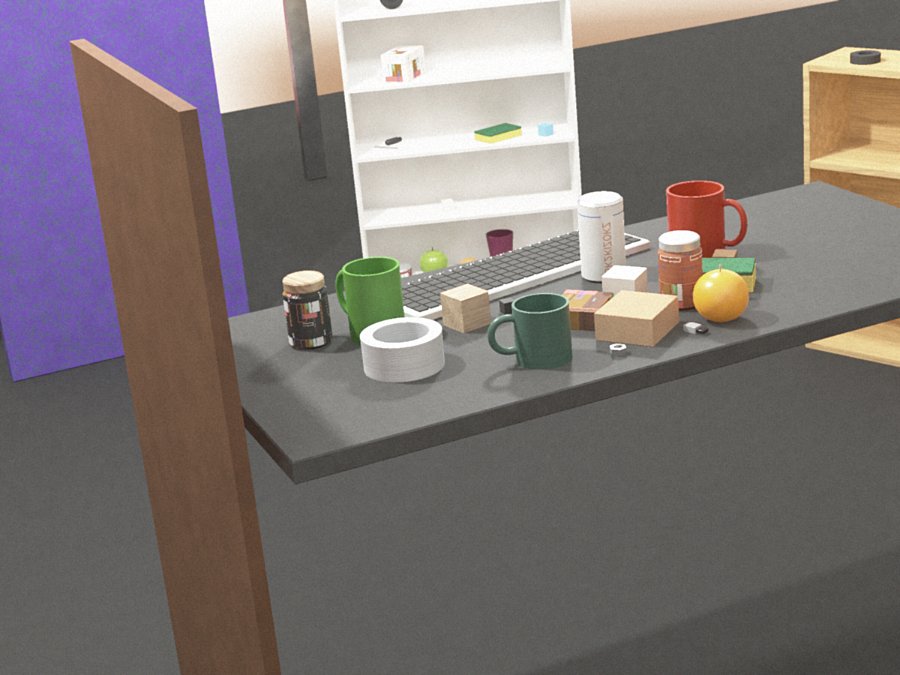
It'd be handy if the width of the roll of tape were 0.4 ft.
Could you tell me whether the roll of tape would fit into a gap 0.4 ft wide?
yes

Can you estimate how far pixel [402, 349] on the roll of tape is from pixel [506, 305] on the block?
approx. 0.8 ft

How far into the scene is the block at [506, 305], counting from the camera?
approx. 7.3 ft

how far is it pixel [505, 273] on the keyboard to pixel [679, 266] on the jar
approx. 1 ft

